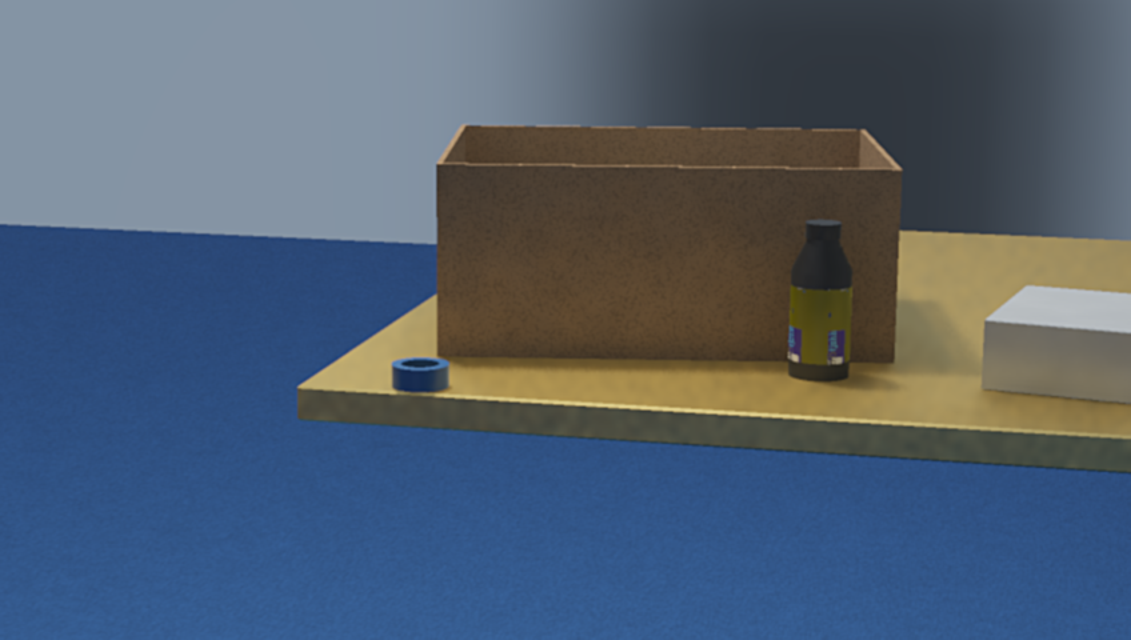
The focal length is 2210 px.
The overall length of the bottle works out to 0.13 meters.
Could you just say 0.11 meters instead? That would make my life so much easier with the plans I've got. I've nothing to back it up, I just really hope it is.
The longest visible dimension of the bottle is 0.13 meters.
